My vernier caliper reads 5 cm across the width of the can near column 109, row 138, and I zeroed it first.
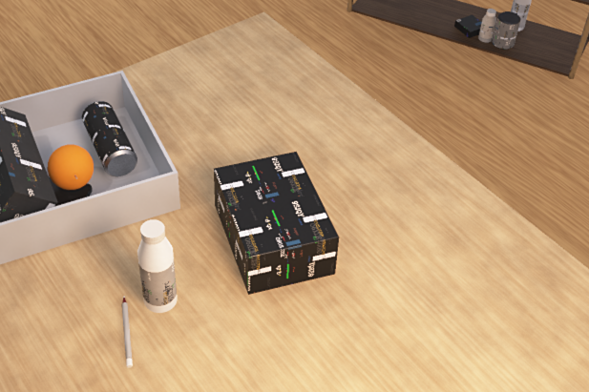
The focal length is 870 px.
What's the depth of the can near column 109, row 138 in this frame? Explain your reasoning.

Real span ≈ 5.0 cm (as stated)
Edges: (94, 145), (124, 131)
Span in pixels = √((124 − 94)² + (145 − 131)²) = 33 px
Distance from the camera = focal length × real span / span in pixels = 870 × 5.0 / 33 = 131.8 cm
